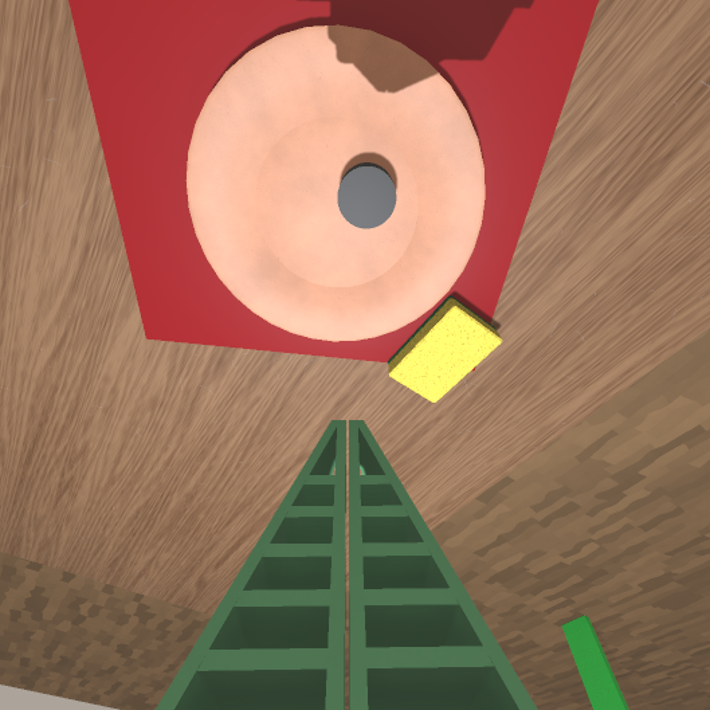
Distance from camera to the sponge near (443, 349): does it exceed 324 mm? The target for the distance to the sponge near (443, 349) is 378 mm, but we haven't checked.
Yes.

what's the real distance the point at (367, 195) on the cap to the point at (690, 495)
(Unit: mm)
Approx. 1927 mm.

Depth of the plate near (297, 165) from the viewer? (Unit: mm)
Approx. 319 mm.

